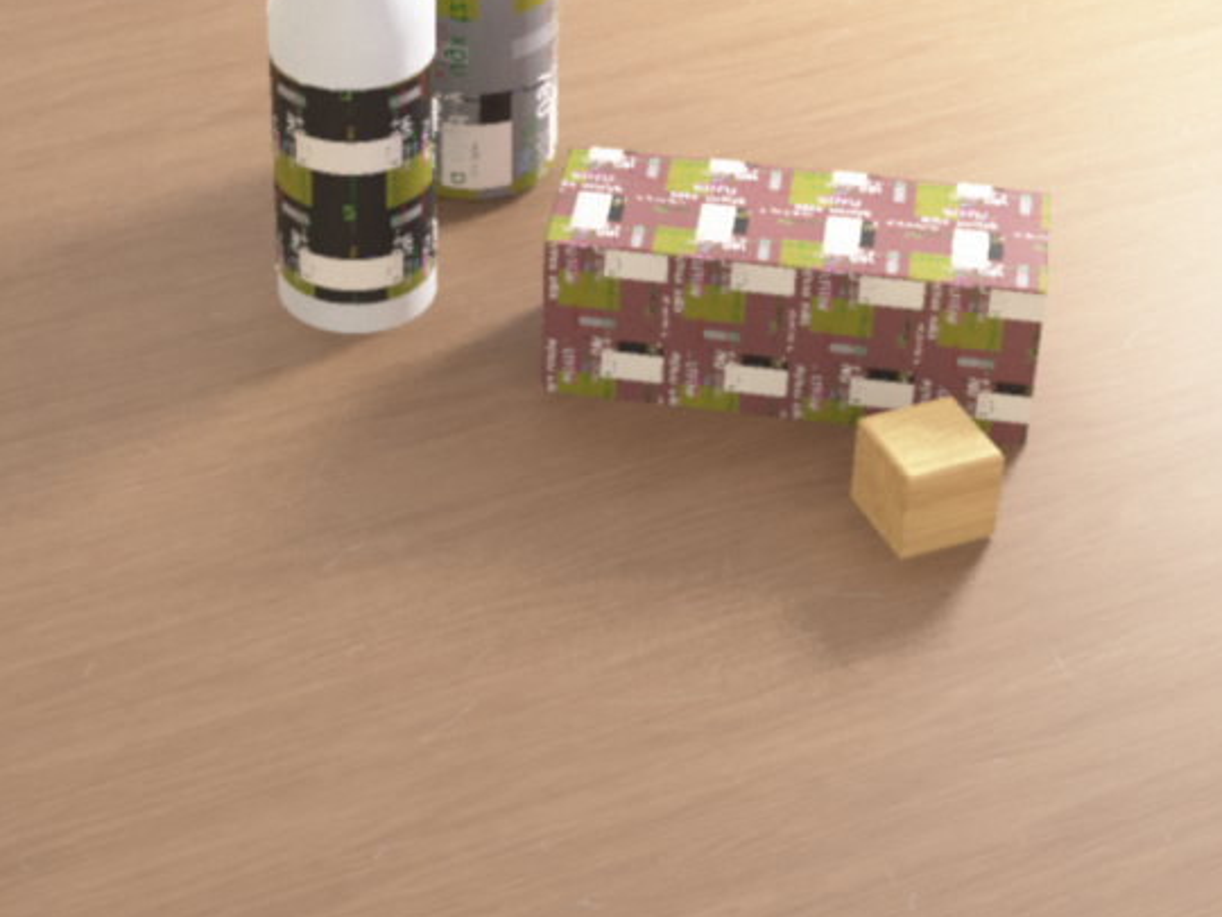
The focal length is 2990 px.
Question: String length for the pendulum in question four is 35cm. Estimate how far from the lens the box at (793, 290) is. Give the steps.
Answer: Physical size: about 19.9 cm
Opposite edges: (544, 263), (1041, 319)
Size in the image = sqrt((1041 - 544)^2 + (319 - 263)^2) = 500 px
Distance = focal length * physical size / size in the image = 2990 * 19.9 / 500 = 119.0 cm
